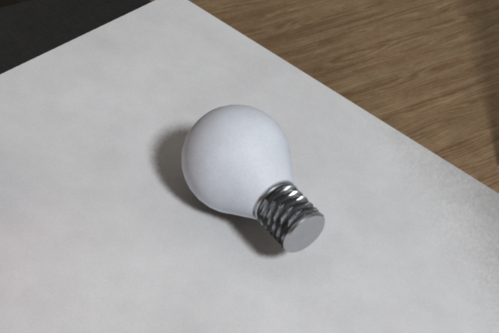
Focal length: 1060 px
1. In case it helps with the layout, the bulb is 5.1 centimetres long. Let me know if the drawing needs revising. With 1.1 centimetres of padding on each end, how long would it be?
That would be 7.3 centimetres.
